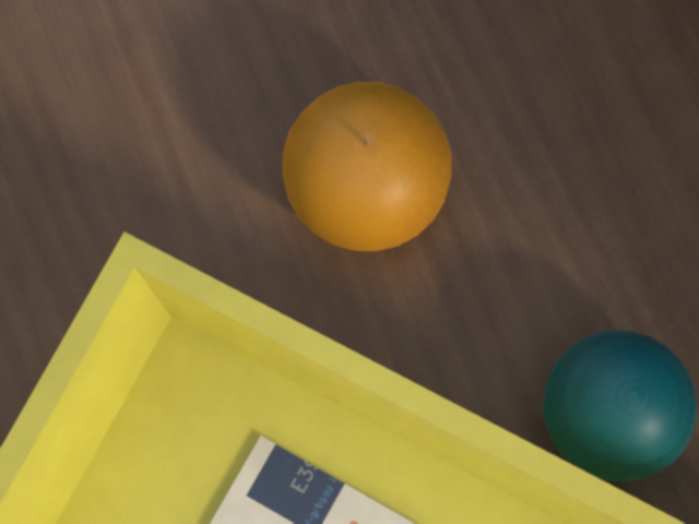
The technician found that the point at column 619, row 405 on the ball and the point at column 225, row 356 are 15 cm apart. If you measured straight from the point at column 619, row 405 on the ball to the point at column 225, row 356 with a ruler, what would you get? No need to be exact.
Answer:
15 cm
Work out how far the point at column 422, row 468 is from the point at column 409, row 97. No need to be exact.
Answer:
14 cm
